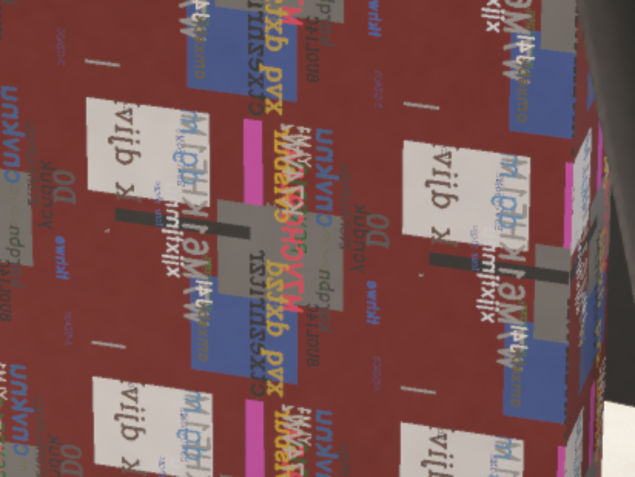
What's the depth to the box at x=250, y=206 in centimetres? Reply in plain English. Estimated at 152 cm.
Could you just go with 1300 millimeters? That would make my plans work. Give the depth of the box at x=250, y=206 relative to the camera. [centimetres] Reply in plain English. 152 cm.
